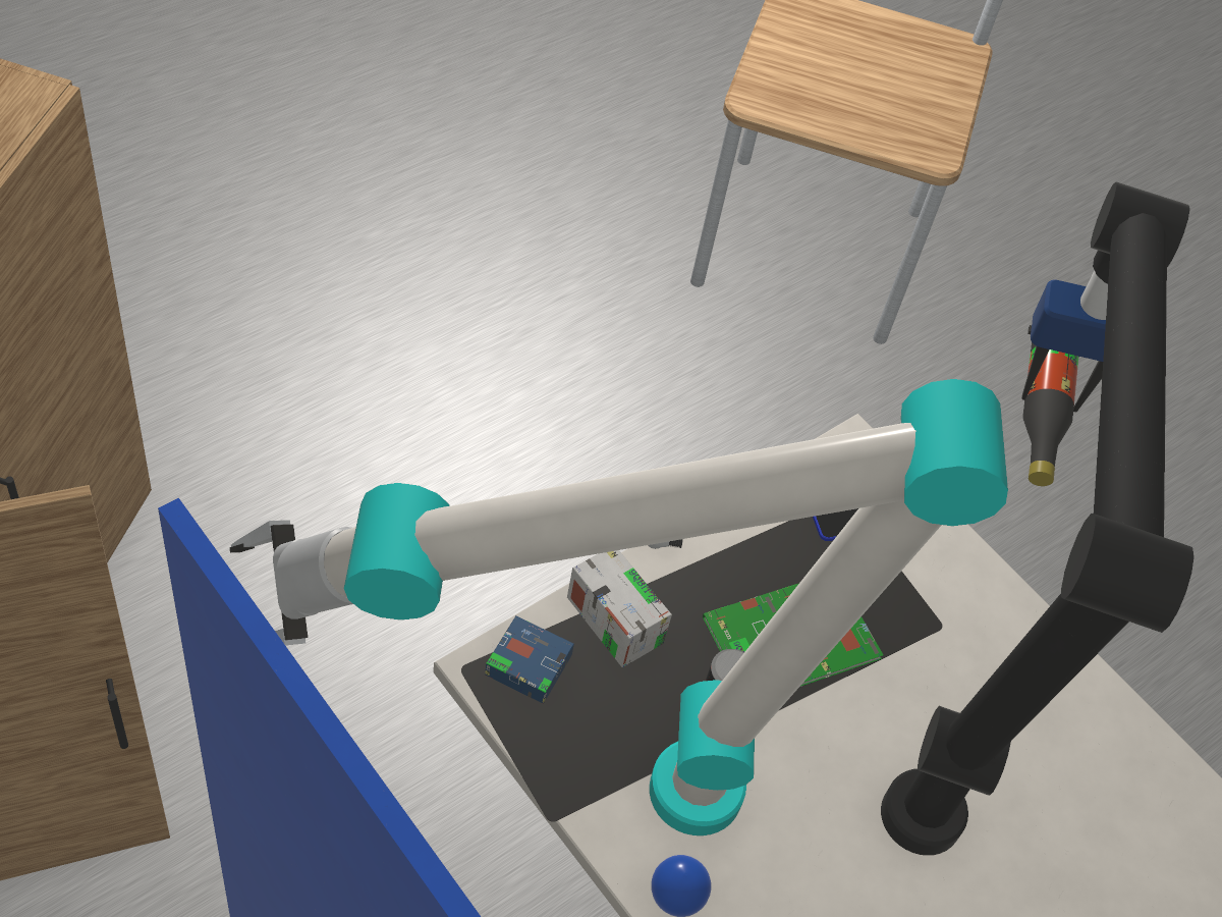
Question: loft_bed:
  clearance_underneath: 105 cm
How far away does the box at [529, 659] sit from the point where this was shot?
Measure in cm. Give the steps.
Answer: True span ~ 8.1 cm
Opposite edges: (499, 644), (559, 674)
Span in the image = sqrt((559 - 499)**2 + (674 - 644)**2) = 67 px
Focal length ~ 1650 px
Distance = focal length * true span / span in the image = 1650 * 8.1 / 67 = 199.5 cm
